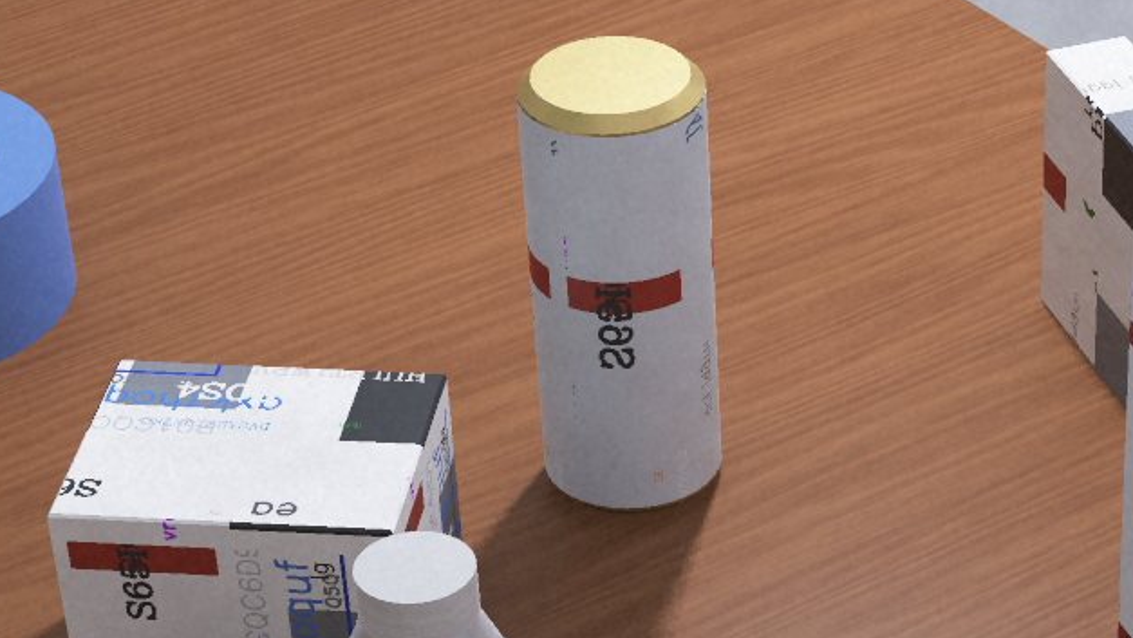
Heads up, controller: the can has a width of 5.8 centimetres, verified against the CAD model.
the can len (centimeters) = 15.7
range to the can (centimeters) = 118.4
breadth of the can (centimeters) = 5.8
